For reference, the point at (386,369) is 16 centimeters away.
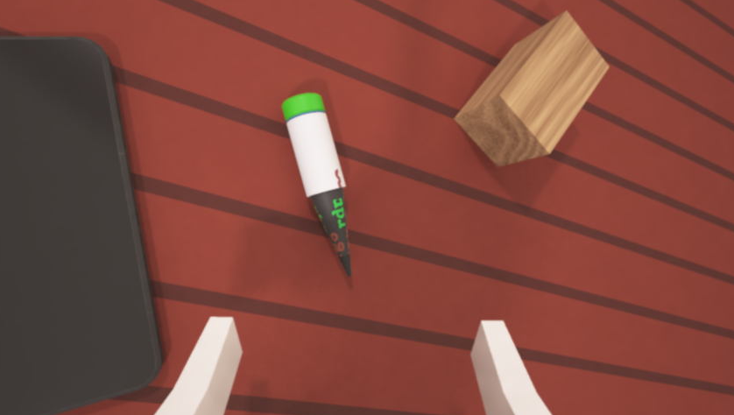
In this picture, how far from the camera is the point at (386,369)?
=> 16 centimeters
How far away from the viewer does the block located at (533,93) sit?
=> 15.7 centimeters
